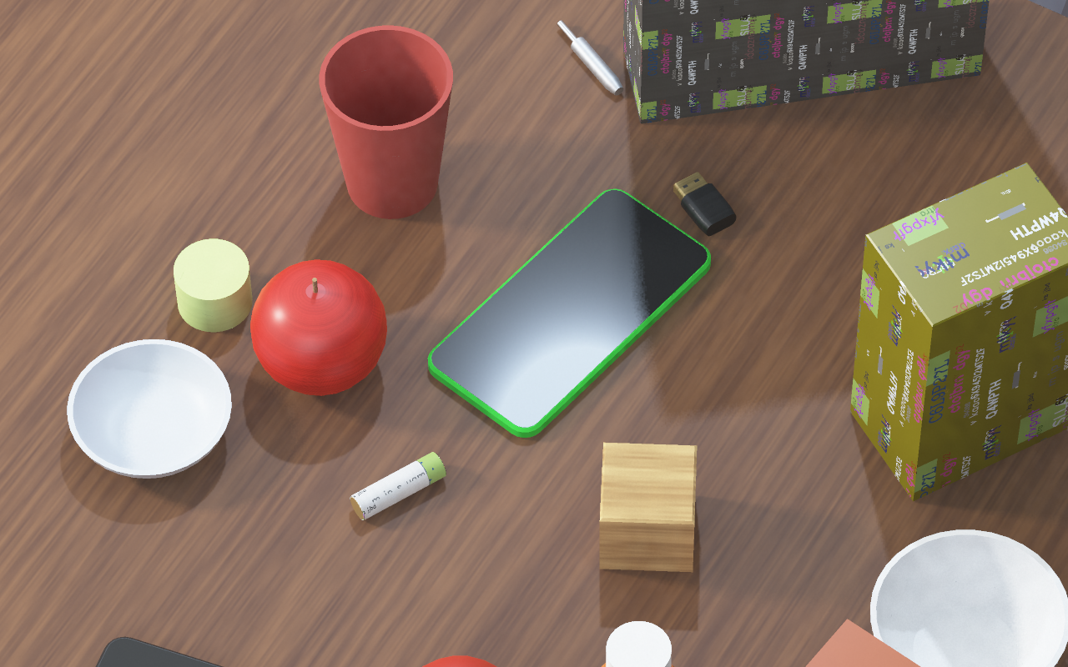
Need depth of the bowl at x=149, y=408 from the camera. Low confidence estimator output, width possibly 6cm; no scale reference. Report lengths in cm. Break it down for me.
Real size ≈ 8.4 cm
Endpoints: (68, 408), (230, 408)
Size in the image = 230 - 68 = 162 px
Focal length ≈ 4390 px
Distance from the camera = focal length × real size / size in the image = 4390 × 8.4 / 162 = 227.6 cm
